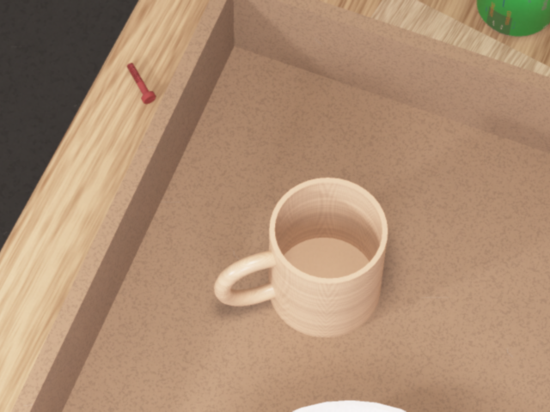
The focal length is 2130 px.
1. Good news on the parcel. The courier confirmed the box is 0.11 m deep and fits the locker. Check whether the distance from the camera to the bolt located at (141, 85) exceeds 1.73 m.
No
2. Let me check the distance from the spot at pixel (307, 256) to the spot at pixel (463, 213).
0.1 m
